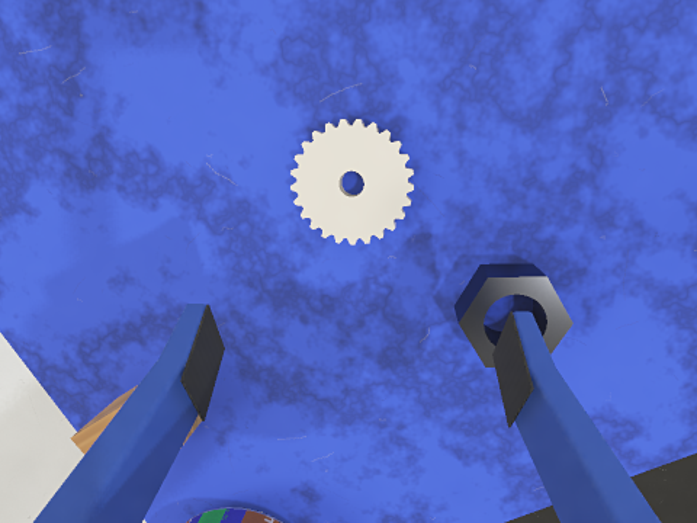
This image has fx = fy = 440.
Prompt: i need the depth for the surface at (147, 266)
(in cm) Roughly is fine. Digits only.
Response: 21

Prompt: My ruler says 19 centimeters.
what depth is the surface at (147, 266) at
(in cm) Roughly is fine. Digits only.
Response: 19

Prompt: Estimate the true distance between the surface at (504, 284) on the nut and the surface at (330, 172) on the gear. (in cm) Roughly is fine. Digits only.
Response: 7

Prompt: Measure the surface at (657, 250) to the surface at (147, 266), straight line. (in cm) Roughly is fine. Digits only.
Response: 20

